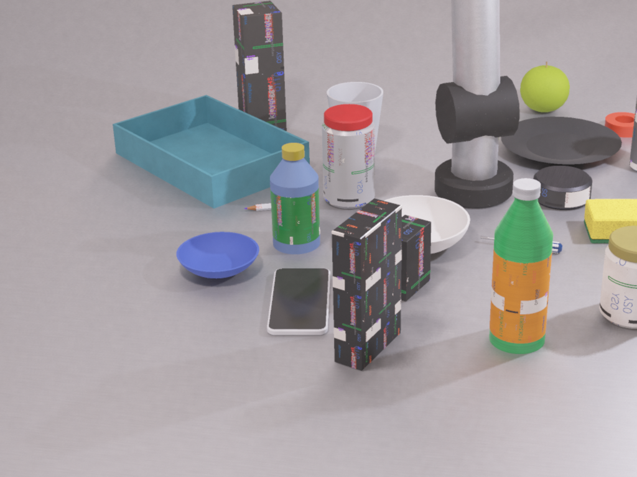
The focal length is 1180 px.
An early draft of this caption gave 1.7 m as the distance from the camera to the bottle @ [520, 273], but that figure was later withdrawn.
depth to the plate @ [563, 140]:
1.9 m
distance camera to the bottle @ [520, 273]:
1.3 m
